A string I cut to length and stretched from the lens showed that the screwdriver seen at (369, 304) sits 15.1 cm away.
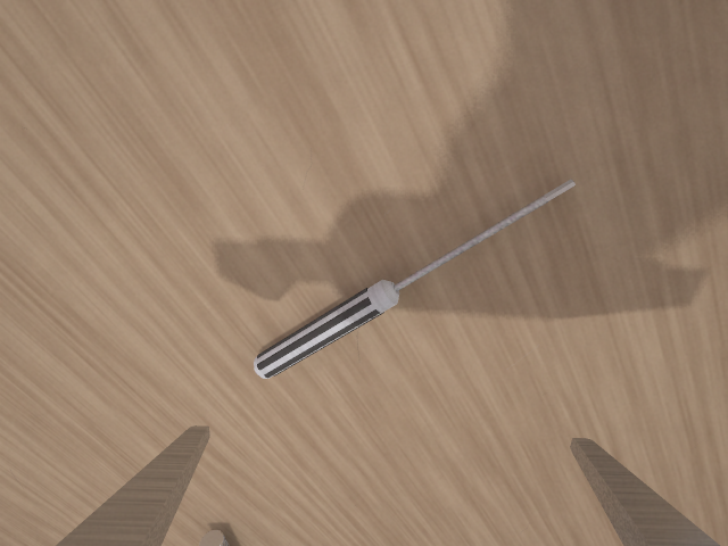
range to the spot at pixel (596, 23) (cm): 11.4
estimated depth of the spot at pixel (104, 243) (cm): 15.9
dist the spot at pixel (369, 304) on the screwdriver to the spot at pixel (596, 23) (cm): 11.1
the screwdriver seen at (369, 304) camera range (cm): 15.1
